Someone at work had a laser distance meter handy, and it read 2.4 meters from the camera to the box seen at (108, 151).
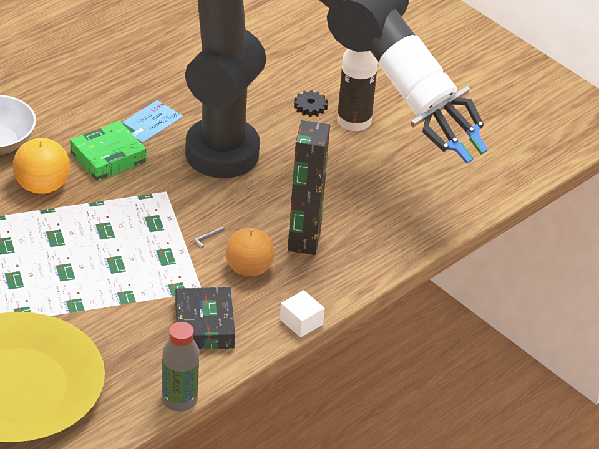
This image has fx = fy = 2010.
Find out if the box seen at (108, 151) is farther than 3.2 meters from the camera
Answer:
no
